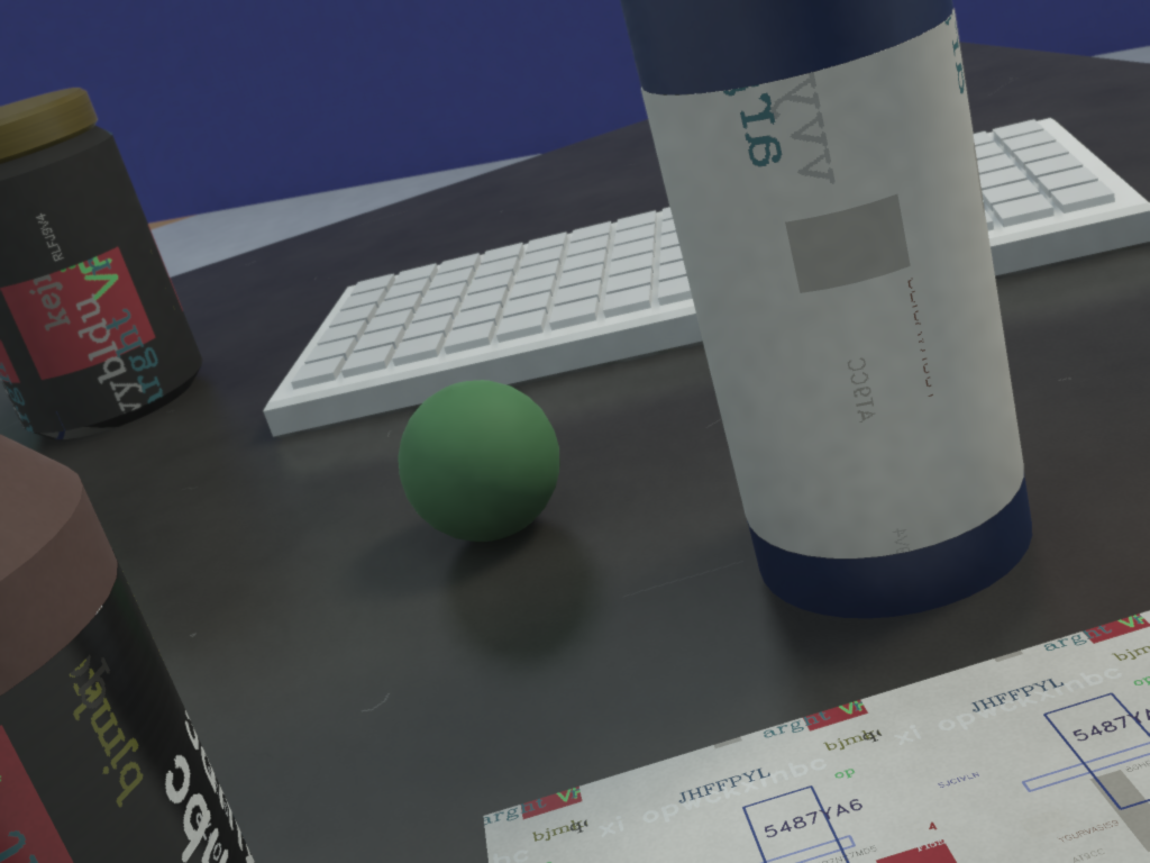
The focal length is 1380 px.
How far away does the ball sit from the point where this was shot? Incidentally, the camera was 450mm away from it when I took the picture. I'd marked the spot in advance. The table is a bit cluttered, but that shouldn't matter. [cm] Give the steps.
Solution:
Distance: about 45.0 cm (from the question)
Answer: 45.0 cm
